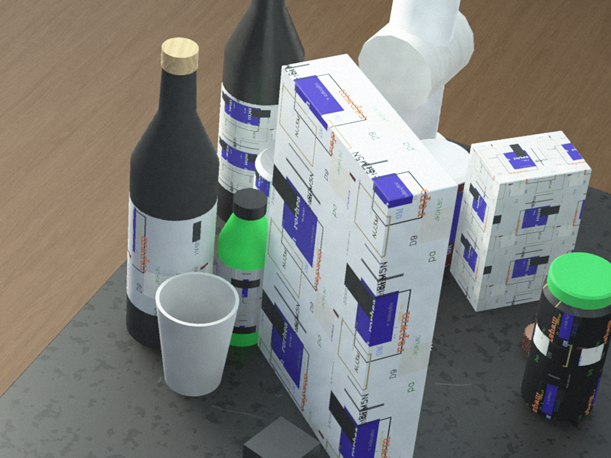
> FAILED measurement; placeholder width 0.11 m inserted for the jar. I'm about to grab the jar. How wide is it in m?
0.07 m
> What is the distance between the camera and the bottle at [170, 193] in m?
1.51 m
